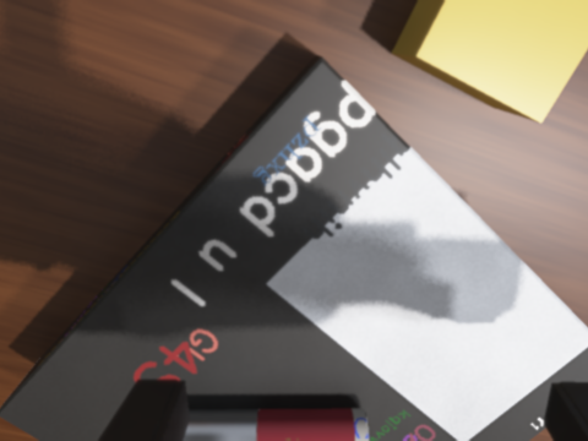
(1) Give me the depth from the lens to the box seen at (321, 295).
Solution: 126 mm
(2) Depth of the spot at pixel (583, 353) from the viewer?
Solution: 133 mm
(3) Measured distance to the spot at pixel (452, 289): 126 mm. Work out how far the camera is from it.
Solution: 126 mm
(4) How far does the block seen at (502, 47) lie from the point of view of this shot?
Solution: 104 mm
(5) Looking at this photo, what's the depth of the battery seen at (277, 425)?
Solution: 128 mm
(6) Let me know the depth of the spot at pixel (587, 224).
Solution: 148 mm
